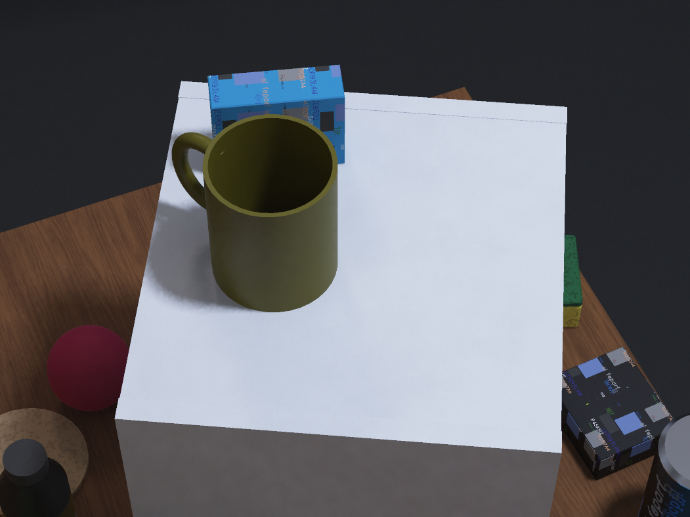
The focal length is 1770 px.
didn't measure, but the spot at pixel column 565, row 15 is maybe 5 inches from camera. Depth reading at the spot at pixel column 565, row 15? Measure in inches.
101.6
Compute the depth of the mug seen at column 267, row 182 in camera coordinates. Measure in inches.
43.2
